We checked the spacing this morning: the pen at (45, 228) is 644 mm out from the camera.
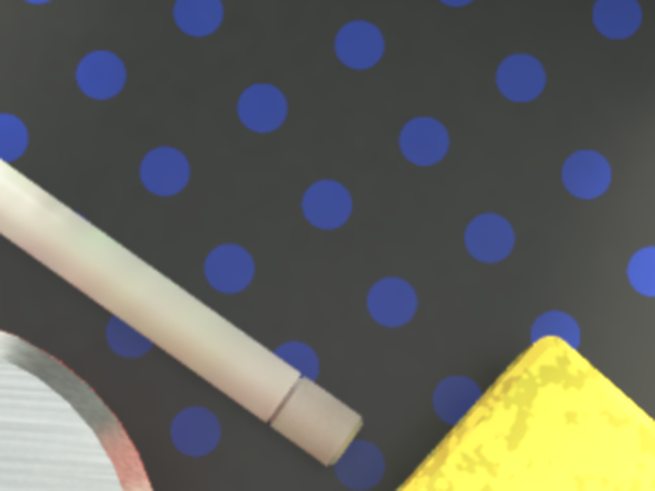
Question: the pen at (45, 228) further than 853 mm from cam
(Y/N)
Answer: N.

